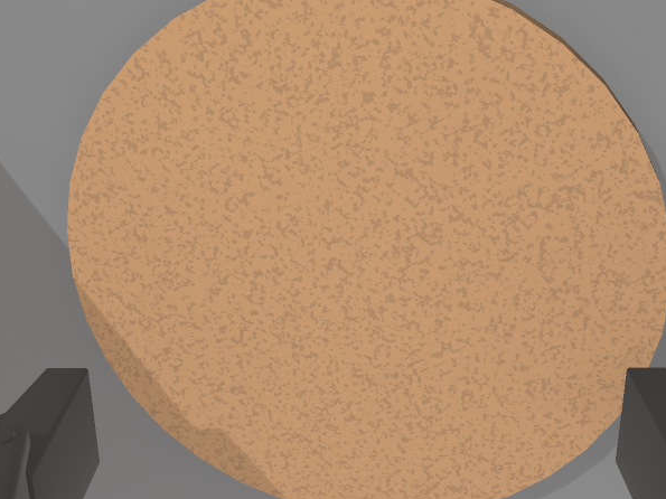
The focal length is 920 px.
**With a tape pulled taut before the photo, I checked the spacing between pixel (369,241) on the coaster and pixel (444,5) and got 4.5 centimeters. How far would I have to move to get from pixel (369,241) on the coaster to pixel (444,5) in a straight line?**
According to the information above, 4.5 centimeters.

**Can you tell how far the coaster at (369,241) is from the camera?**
Depth: 17 centimeters.

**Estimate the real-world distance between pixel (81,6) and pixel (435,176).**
I get 7 centimeters.

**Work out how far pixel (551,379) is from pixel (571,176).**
I get 4.2 centimeters.

